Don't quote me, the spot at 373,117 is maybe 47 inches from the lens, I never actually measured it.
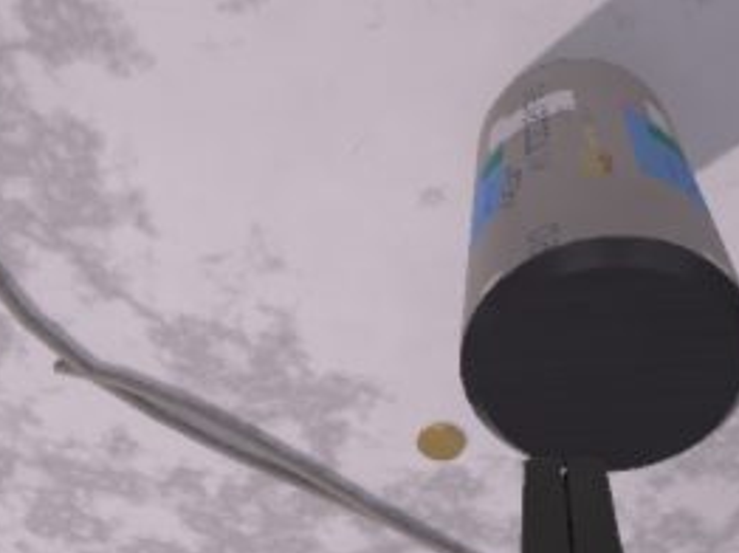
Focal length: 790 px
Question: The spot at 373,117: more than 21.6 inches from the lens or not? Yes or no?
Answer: No

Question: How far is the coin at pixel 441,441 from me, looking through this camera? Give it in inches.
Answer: ~13.6 inches

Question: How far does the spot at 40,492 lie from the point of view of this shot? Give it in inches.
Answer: ~15.8 inches

